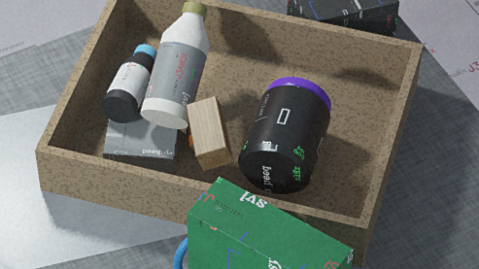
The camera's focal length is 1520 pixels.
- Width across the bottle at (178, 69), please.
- 0.06 m.
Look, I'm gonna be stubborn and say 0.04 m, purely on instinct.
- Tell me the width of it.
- 0.06 m.
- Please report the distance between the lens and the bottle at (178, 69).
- 1.82 m.
